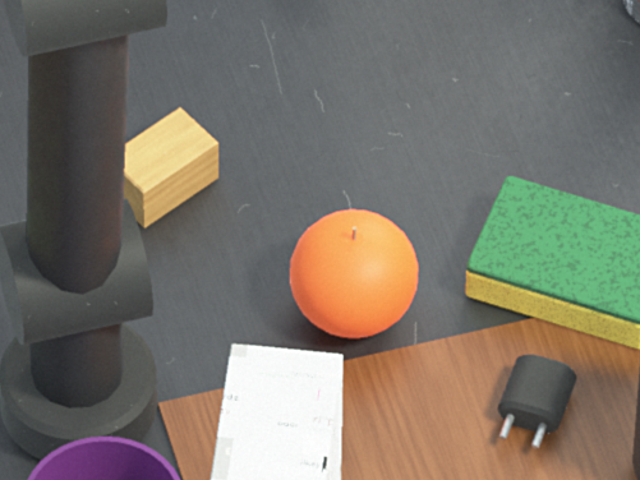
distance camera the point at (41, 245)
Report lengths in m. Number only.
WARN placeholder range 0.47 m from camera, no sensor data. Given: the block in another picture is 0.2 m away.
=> 3.48
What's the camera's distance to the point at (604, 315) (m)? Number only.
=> 3.65
